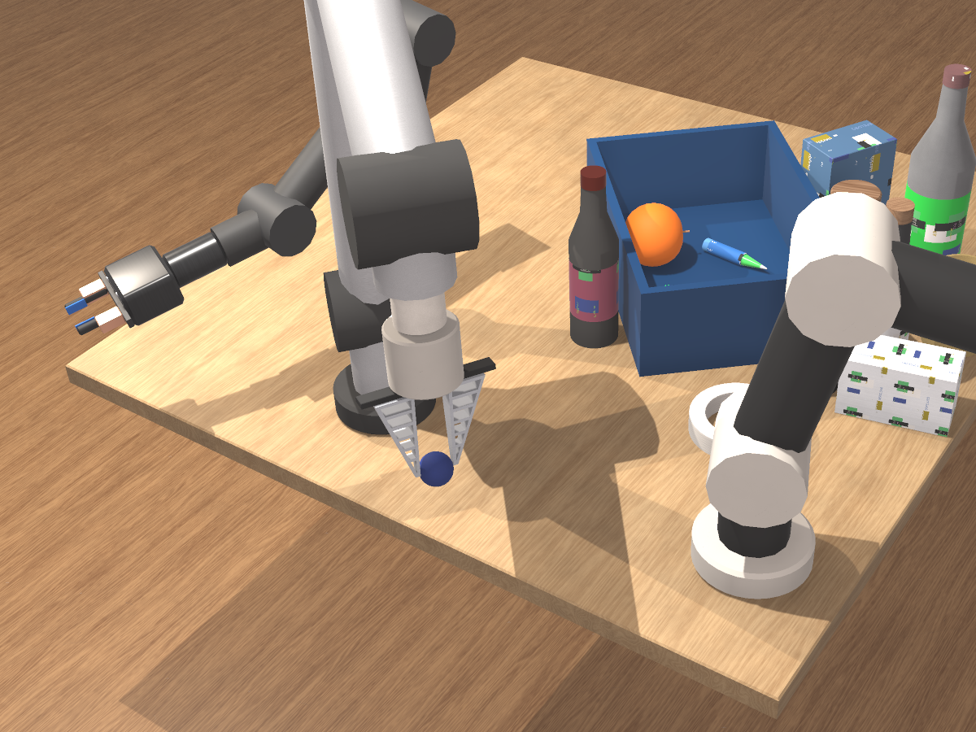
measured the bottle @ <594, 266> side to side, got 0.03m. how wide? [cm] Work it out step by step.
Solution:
True size = 3.0 cm (given)
No estimate is needed, so the answer is 3.0 cm.
